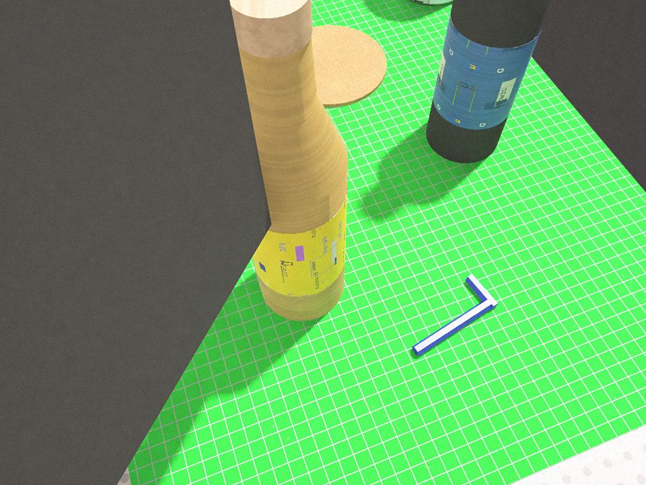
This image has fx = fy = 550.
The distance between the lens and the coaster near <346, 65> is 50.1cm.
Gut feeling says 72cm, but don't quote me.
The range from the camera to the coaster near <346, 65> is 50.1cm.
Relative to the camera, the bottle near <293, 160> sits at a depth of 24.3cm.
